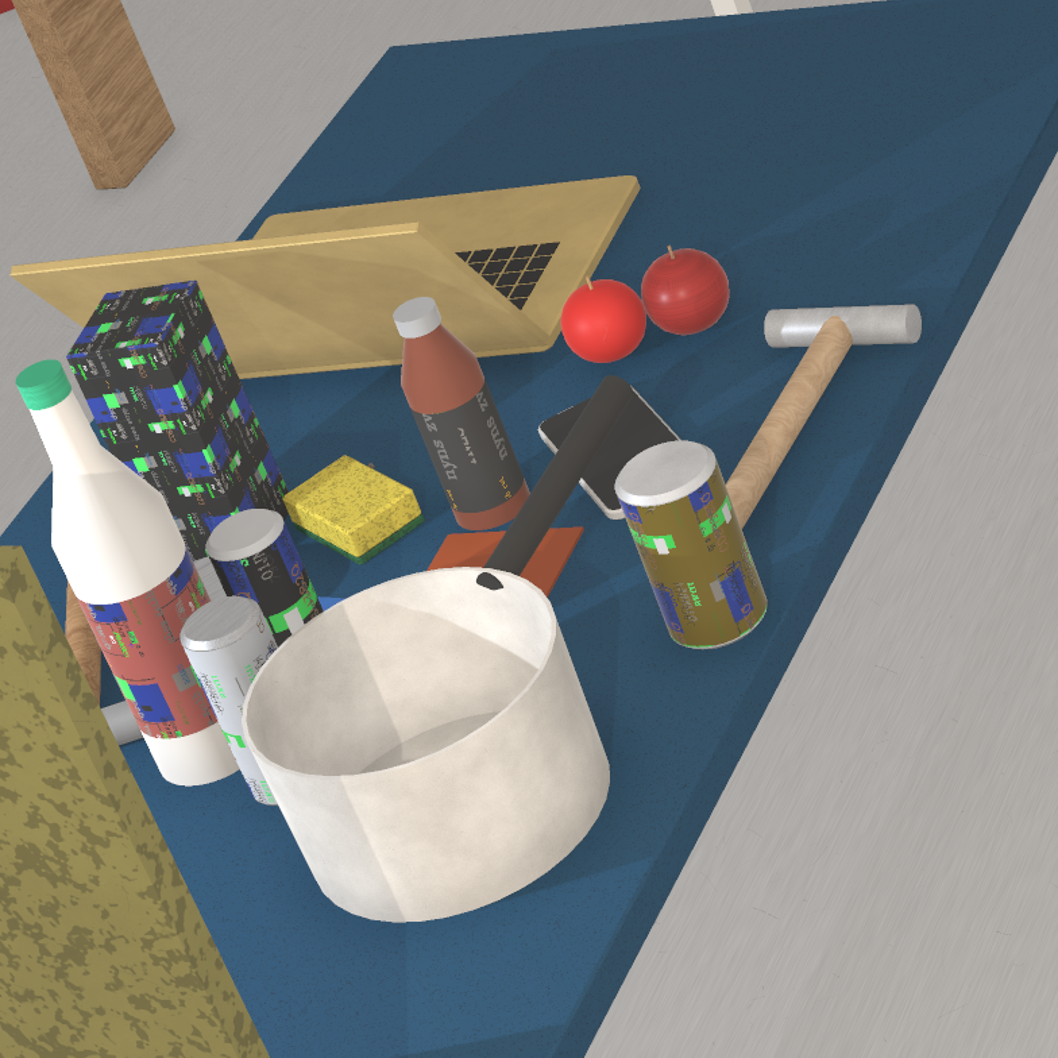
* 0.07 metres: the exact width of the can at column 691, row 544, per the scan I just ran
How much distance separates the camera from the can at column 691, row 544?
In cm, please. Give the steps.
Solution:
Physical size ≈ 7.0 cm, as given
Endpoints: (643, 562), (740, 527)
Size in the image = √((740 − 643)² + (562 − 527)²) = 103 px
Focal length ≈ 3740 px
Depth = focal length × physical size ÷ size in the image = 3740 × 7.0 ÷ 103 = 254.2 cm
